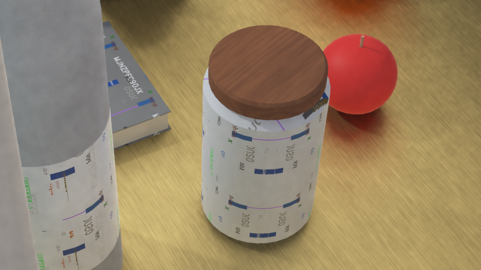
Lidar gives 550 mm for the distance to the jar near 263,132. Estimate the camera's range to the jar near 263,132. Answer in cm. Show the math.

Distance from the camera = 55.0 cm (as stated)
Answer: 55.0 cm
